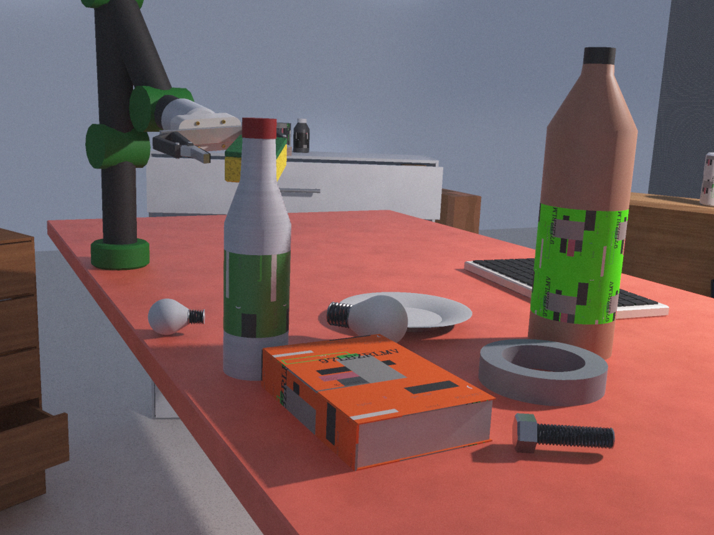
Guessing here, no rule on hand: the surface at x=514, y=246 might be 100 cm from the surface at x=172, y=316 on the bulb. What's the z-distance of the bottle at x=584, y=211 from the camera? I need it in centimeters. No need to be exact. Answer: I'd say 74 cm.
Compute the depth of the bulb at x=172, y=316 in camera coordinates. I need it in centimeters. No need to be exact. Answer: 78 cm, roughly.
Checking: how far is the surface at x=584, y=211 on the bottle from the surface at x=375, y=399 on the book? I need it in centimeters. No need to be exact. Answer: approx 32 cm
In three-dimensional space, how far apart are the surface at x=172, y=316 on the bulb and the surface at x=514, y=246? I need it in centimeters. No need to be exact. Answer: approx 81 cm
